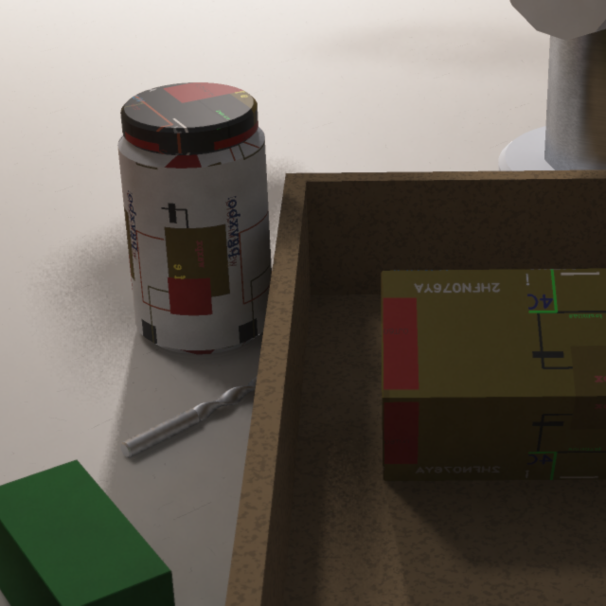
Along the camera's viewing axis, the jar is 75.8 centimeters out.
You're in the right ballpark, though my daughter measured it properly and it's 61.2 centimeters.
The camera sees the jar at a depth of 61.2 centimeters.
